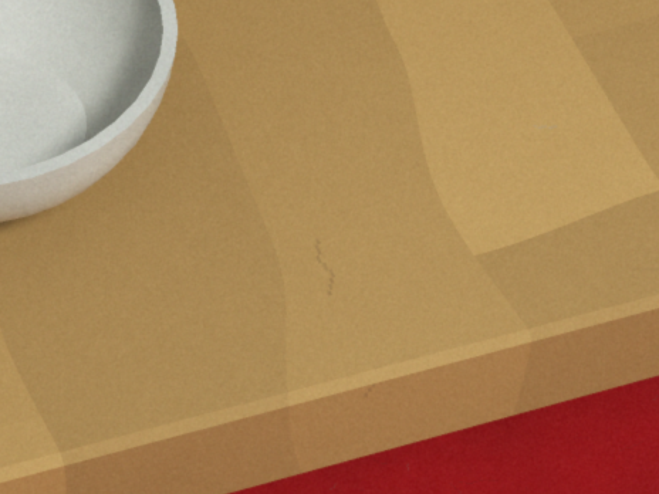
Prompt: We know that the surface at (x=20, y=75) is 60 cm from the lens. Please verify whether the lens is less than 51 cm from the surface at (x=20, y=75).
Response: No.

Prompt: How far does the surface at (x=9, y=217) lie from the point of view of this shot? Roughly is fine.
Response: About 54 cm.

